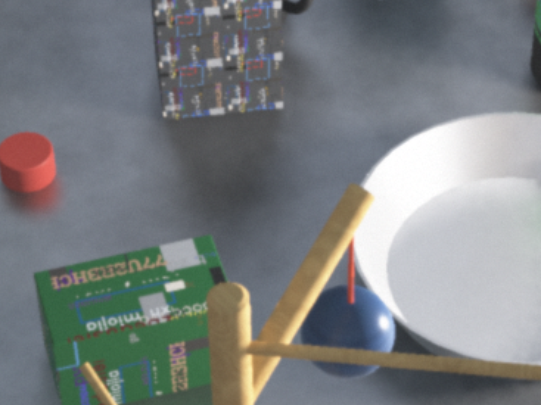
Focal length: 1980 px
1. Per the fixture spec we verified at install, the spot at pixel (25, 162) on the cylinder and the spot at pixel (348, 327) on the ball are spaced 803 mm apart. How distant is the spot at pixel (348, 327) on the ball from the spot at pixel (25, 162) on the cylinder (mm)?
803 mm
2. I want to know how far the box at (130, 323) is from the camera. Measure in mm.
1640 mm
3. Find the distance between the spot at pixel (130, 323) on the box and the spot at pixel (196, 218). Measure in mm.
236 mm
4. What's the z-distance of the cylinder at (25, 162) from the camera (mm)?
1867 mm
